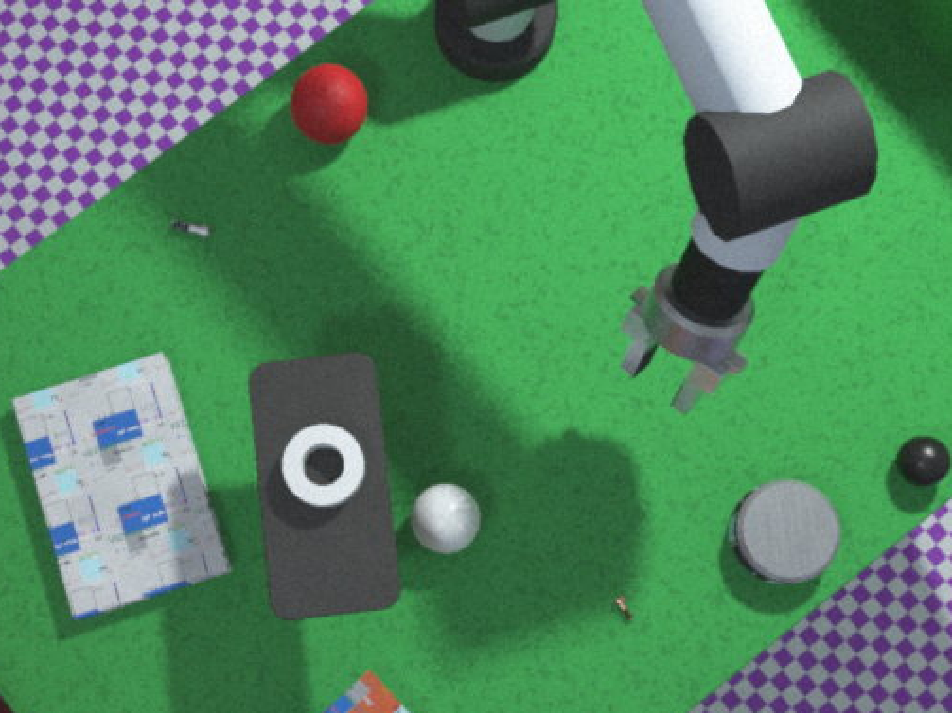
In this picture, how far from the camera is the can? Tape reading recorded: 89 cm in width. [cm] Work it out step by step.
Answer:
89 cm can't be right, so I'll go by the picture.
Actual size ≈ 8.9 cm
Edges: (729, 531), (839, 531)
Size in the image = 839 - 729 = 110 px
Focal length ≈ 1200 px
Depth = focal length × actual size / size in the image = 1200 × 8.9 / 110 = 97.1 cm
